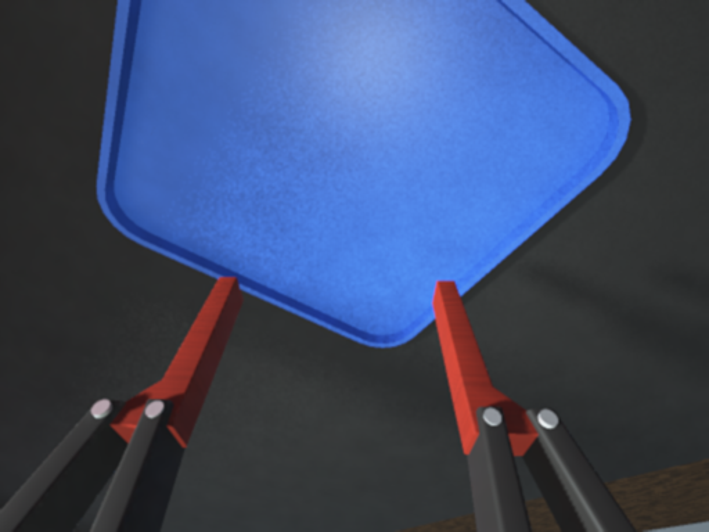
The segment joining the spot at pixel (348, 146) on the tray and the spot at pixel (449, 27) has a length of 0.089 m.
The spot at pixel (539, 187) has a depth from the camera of 0.245 m.
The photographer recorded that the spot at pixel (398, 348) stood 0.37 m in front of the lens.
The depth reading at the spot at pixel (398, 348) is 0.37 m.
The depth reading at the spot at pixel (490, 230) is 0.268 m.
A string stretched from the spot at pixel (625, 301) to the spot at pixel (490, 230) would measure 0.154 m.
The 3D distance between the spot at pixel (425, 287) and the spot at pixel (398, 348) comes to 0.094 m.
